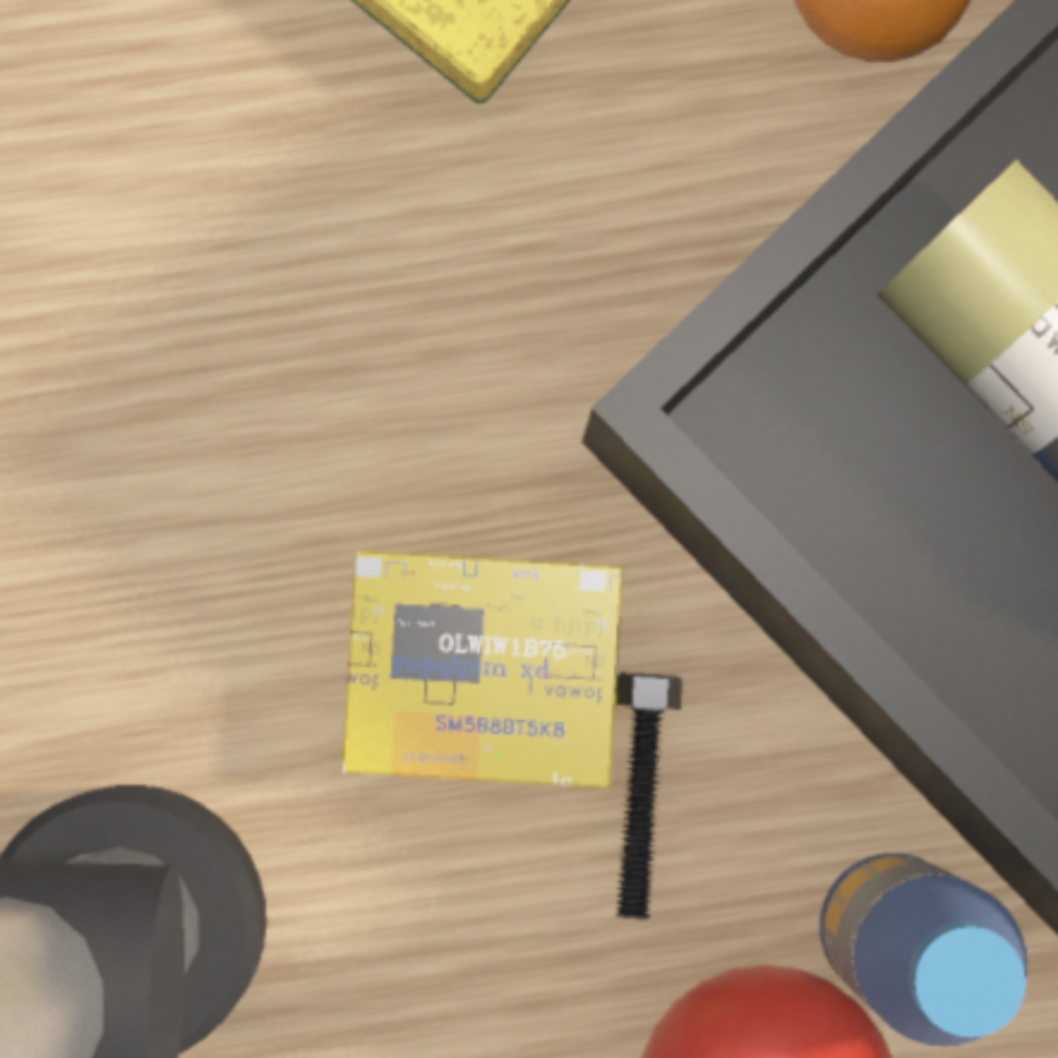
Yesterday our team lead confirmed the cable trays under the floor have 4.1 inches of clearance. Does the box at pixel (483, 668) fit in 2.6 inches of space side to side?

Nope

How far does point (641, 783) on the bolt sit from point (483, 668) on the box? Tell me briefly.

My estimate is 2.6 inches.

